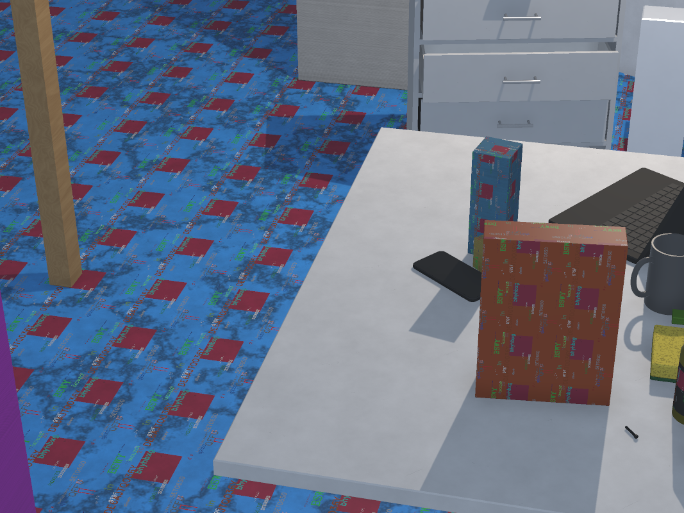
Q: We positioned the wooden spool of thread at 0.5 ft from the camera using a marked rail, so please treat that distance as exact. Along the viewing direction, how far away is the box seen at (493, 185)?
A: Approximately 7.7 ft
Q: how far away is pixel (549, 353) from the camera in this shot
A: Approximately 6.6 ft
